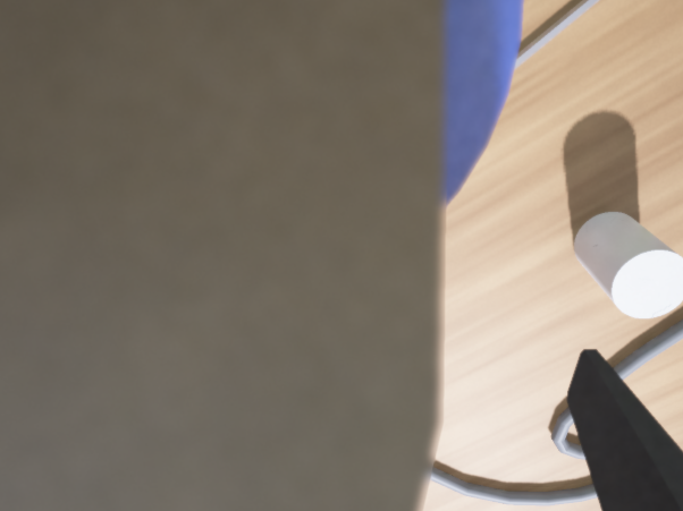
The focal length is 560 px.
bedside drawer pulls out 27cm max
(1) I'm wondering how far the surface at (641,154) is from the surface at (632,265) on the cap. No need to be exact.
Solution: 4cm
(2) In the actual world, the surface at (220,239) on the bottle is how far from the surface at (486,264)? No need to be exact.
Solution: 19cm
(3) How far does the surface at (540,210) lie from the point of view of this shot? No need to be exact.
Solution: 18cm
